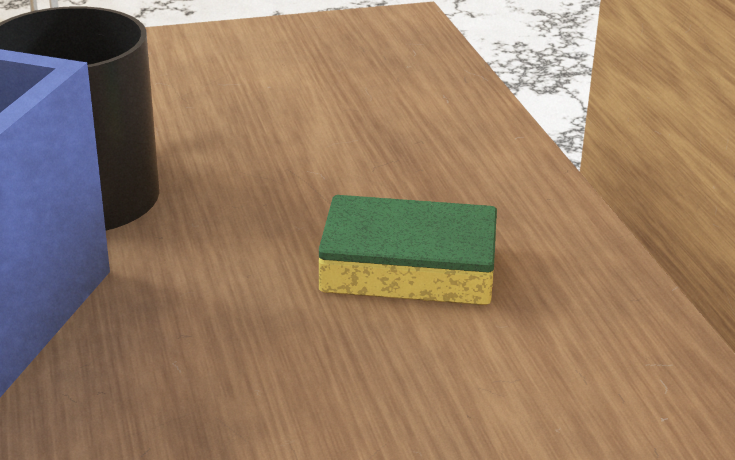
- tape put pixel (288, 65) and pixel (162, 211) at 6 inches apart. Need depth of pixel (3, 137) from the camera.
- About 15.4 inches.
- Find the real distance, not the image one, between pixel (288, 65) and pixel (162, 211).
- 6 inches.
